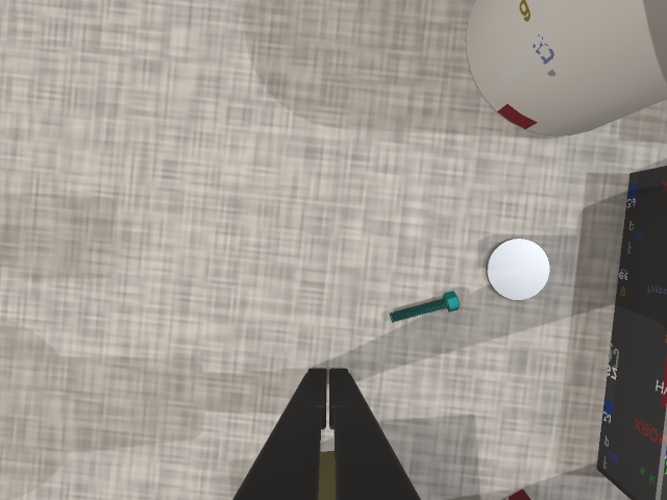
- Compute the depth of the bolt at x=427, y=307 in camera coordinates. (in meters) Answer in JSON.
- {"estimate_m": 0.143}
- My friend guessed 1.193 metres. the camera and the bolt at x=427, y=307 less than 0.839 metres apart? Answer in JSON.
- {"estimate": true}
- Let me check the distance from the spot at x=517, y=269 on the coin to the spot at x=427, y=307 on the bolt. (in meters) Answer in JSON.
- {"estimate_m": 0.036}
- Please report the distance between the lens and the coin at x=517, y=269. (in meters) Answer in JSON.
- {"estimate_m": 0.144}
